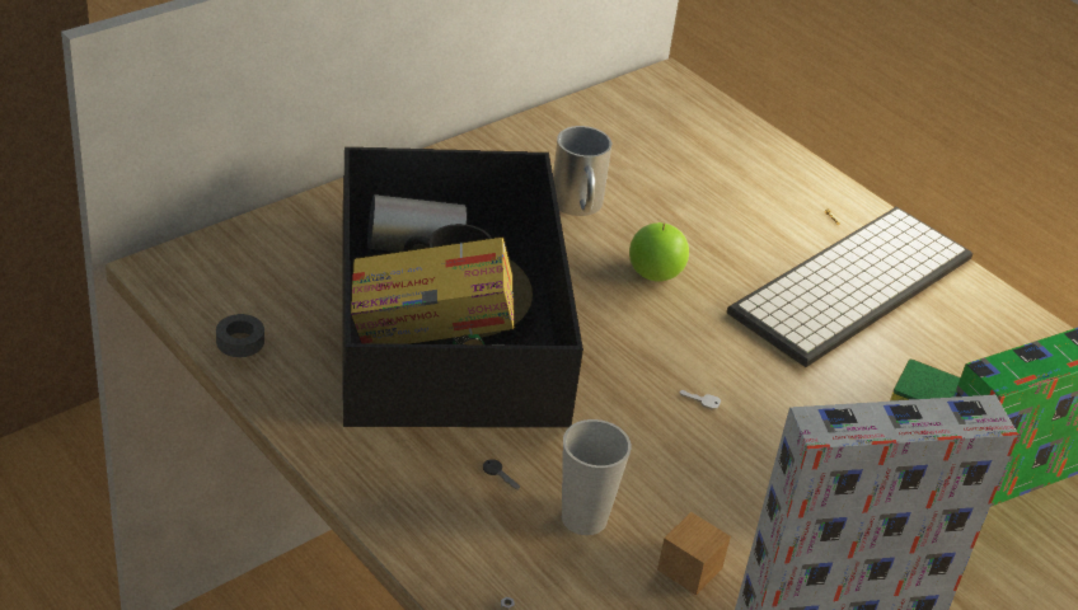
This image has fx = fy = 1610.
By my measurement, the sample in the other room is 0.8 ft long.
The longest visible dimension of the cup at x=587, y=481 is 0.4 ft.
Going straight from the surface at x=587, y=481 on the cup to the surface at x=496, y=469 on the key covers 0.5 ft.
